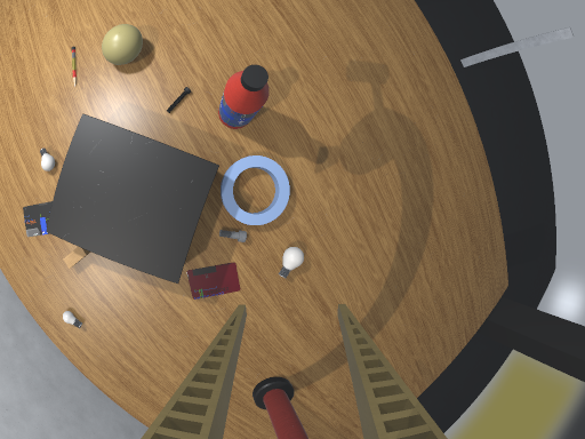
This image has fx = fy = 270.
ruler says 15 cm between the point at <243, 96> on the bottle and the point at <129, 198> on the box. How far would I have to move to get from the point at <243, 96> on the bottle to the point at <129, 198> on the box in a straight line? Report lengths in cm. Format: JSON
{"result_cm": 15}
